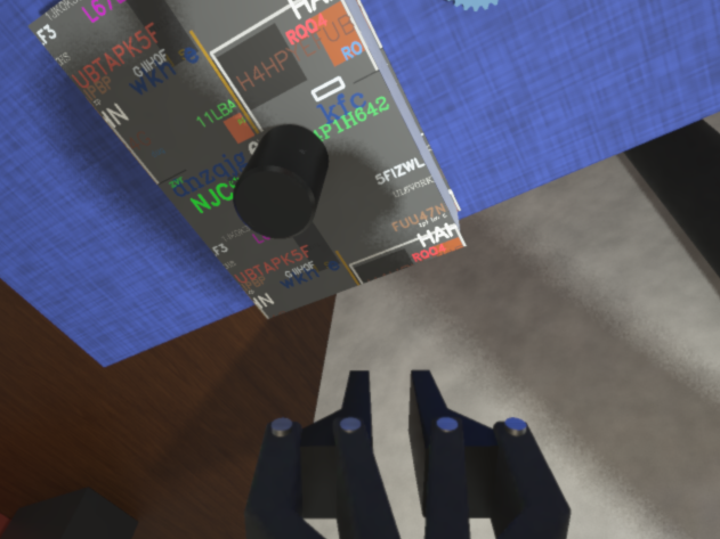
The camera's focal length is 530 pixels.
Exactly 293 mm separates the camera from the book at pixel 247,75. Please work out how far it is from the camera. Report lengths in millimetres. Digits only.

293

